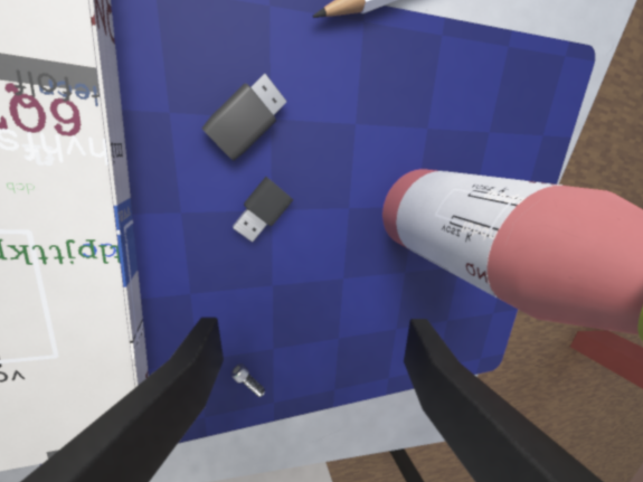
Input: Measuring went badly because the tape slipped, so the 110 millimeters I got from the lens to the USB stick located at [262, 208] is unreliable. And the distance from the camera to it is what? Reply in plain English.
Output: I'd say 137 millimeters.
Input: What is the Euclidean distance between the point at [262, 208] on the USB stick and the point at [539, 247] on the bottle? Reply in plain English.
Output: About 108 millimeters.
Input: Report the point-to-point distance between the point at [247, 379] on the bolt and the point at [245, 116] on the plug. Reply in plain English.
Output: About 145 millimeters.
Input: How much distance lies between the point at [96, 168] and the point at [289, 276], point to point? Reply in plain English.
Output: Straight line: 101 millimeters.
